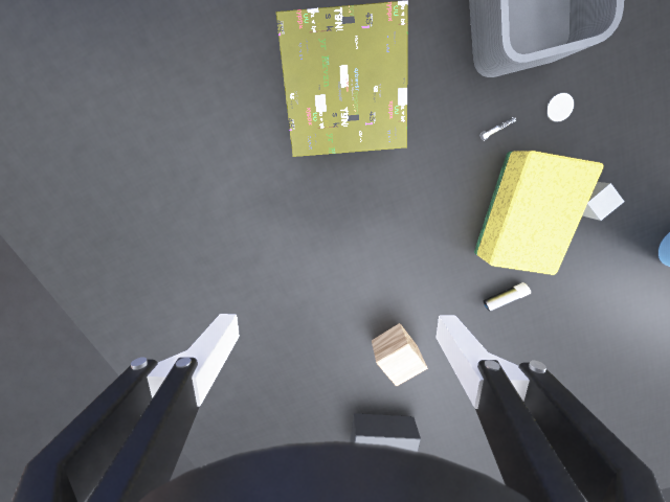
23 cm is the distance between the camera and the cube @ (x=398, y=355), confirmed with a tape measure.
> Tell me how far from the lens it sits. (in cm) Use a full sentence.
The cube @ (x=398, y=355) sits 23 cm from the camera.
